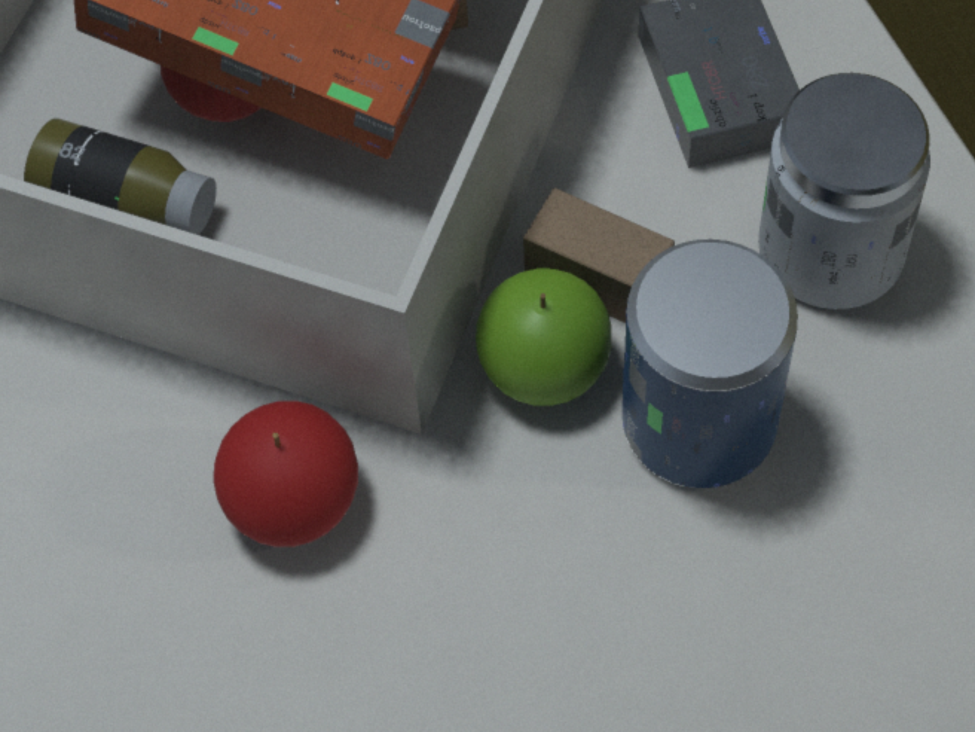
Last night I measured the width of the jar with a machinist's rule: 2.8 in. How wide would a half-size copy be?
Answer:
It works out to 1.4 in.
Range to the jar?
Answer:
It's 35.4 in away.
